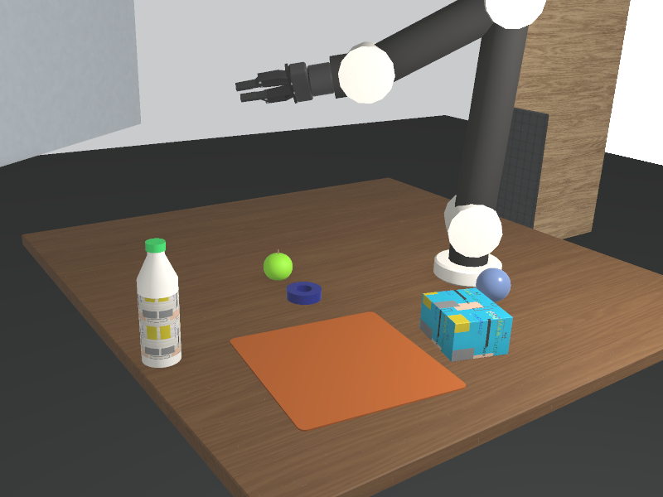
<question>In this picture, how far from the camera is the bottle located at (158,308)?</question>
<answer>108.5 centimetres</answer>
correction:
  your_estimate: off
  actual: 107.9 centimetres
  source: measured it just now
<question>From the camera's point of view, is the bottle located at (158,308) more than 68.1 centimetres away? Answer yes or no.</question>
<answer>yes</answer>
